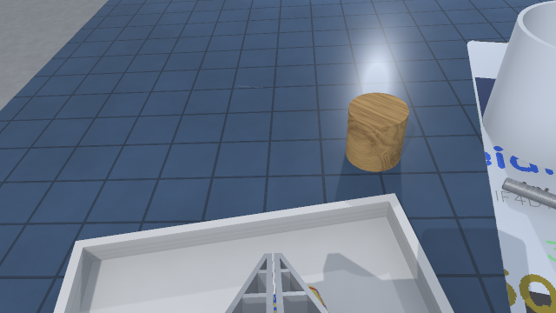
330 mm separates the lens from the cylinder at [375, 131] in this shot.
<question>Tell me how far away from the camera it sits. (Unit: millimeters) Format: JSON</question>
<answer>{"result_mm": 330}</answer>
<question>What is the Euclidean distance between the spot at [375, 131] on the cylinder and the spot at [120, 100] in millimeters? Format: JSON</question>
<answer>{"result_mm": 323}</answer>
